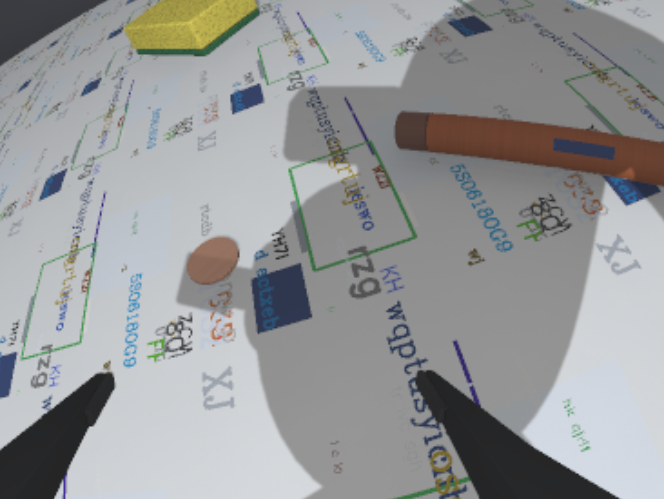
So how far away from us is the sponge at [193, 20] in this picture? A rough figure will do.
approximately 31 centimeters
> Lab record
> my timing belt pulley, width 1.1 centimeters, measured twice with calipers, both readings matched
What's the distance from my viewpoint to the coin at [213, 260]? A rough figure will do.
approximately 19 centimeters
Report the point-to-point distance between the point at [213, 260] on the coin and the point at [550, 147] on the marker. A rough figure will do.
approximately 15 centimeters
